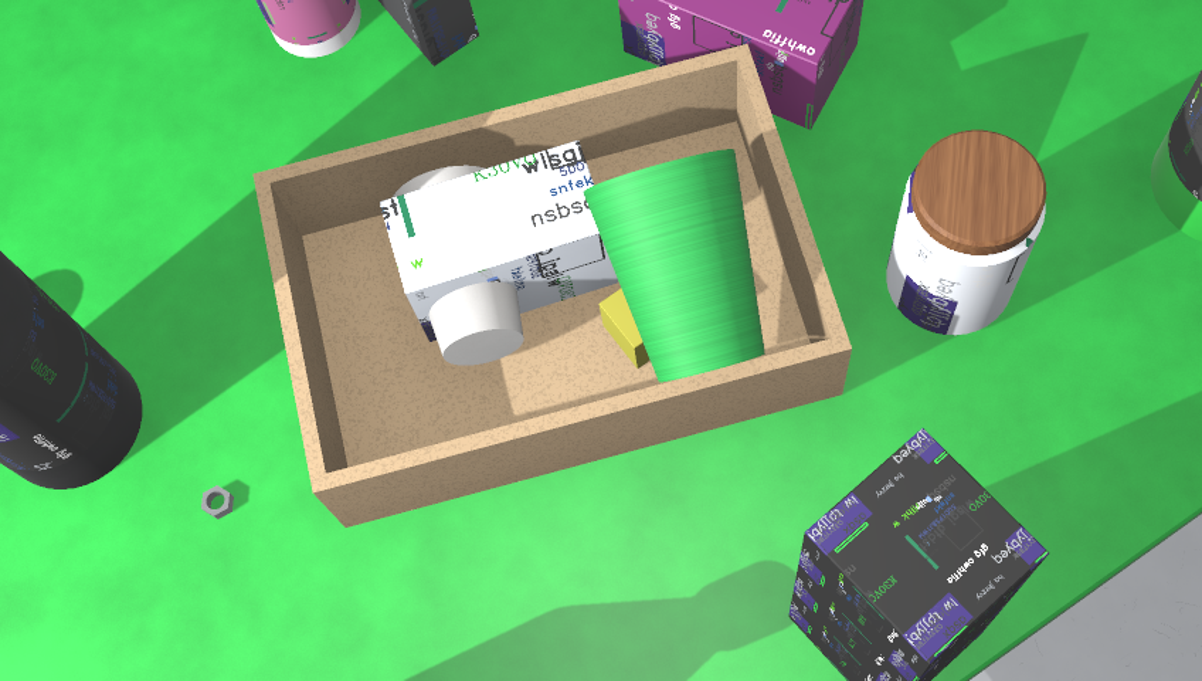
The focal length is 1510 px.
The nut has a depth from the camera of 887 mm.
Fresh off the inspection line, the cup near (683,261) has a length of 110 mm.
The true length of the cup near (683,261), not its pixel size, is 110 mm.
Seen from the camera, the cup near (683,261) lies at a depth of 778 mm.
